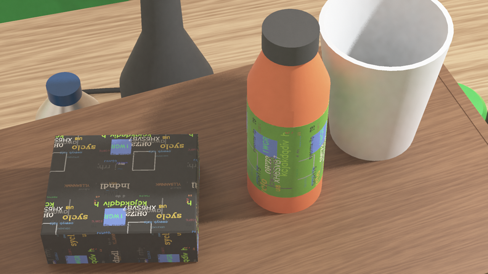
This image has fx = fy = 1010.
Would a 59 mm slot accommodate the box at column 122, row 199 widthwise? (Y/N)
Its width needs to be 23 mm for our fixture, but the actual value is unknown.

N

